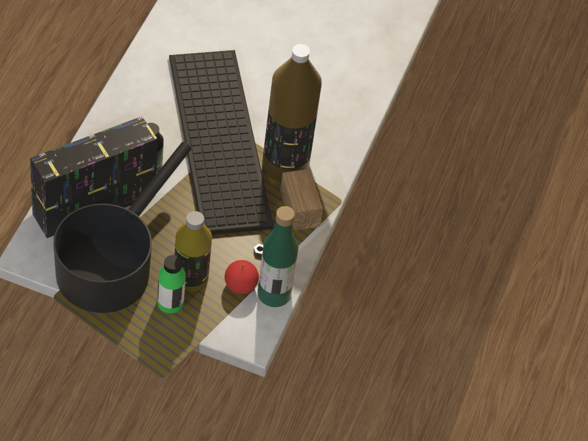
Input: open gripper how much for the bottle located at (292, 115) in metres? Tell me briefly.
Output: 0.09 m
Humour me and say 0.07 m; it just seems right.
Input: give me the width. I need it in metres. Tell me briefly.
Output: Probably around 0.09 m.
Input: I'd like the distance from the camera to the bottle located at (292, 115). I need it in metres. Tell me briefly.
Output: 3.13 m, roughly.
